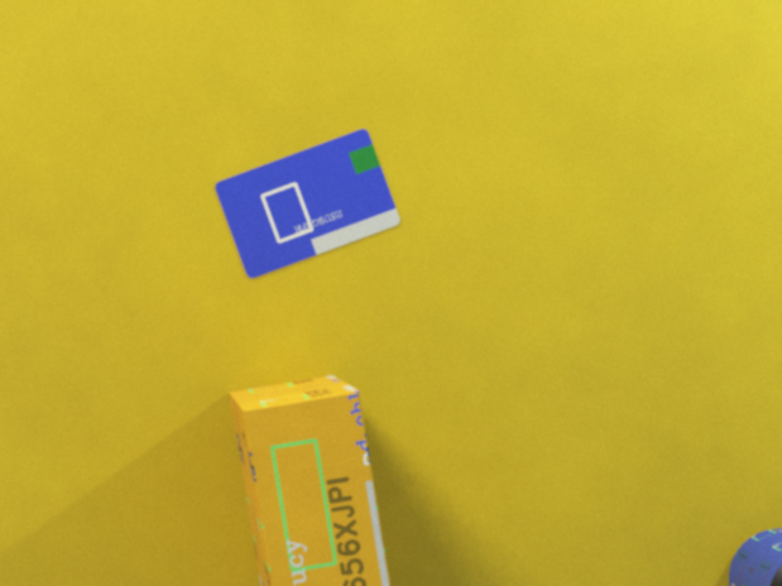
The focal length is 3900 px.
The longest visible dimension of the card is 9 centimeters.
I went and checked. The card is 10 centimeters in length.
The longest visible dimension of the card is 10 centimeters.
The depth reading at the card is 241 centimeters.
